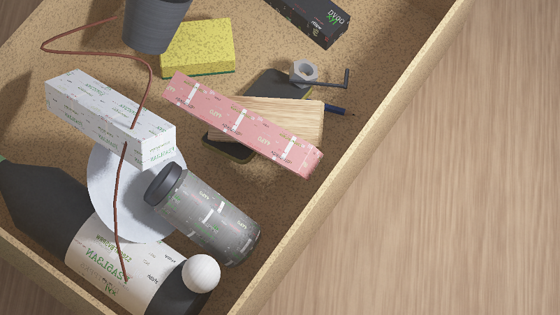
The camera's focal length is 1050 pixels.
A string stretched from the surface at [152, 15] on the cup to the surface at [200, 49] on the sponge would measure 4 inches.
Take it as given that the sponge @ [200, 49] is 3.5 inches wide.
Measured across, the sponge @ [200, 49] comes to 3.5 inches.
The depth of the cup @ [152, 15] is 50.5 inches.
